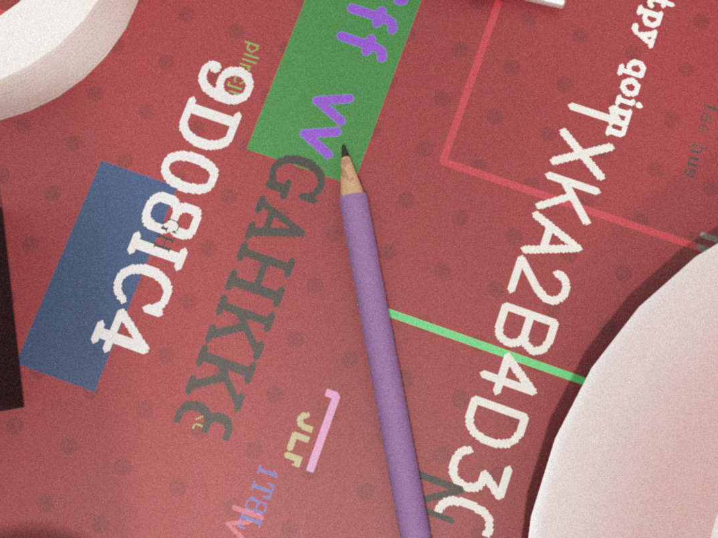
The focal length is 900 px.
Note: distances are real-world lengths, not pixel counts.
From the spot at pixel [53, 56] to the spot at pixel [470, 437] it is 16 cm.
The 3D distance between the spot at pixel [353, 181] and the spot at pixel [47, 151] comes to 9.3 cm.
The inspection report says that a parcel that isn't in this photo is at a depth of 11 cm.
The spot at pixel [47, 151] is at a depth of 26.9 cm.
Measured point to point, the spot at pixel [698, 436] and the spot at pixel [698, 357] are 2.2 cm apart.
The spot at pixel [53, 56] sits 25.3 cm from the camera.
